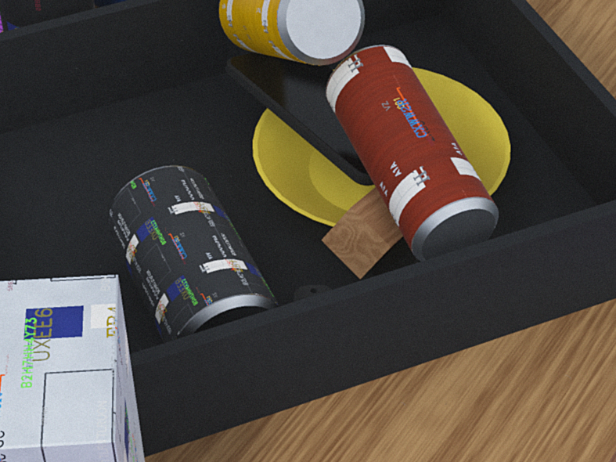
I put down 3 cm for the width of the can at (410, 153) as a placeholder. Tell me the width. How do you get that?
Depth ≈ 84.1 cm
Edges: (369, 175), (449, 130)
Size in the image = √((449 − 369)² + (175 − 130)²) = 92 px
Focal length ≈ 1480 px
True size = depth × size in the image ÷ focal length = 84.1 × 92 ÷ 1480 = 5.2 cm
